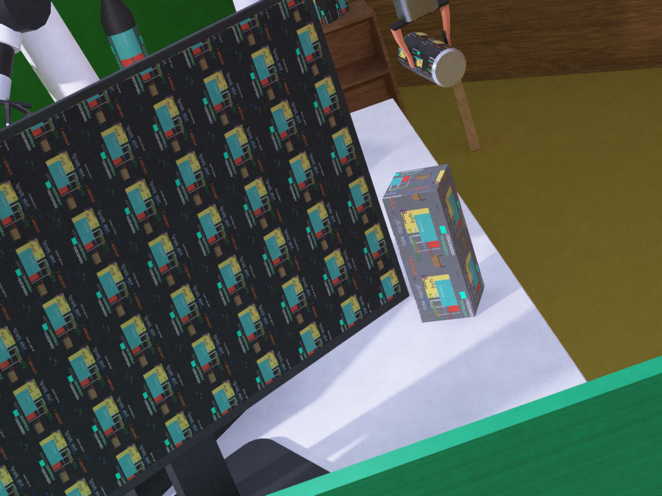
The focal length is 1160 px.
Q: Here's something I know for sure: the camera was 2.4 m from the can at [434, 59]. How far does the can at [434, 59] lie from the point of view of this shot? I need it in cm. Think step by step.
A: Depth = 240.0 cm, as given
So the depth is 240.0 cm.
